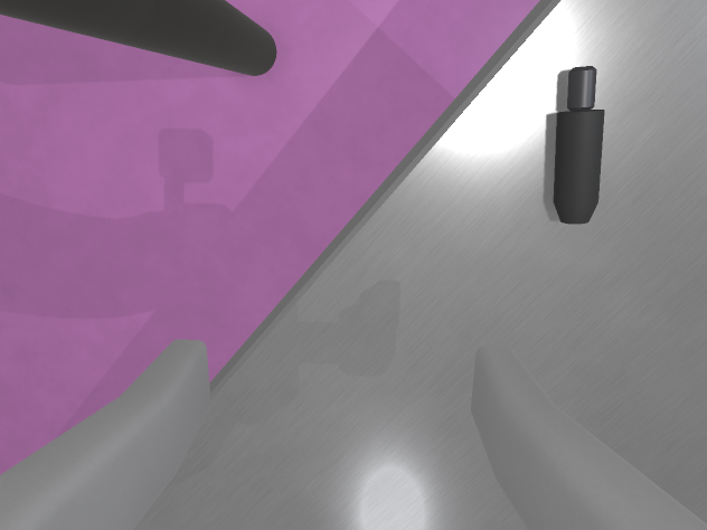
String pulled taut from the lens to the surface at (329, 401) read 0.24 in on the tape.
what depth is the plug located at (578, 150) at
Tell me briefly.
Roughly 7 in.
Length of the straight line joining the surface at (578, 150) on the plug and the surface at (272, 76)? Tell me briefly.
About 36 in apart.
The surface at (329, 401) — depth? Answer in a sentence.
About 9 in, going by the photo. Is 0.24 in a typo?
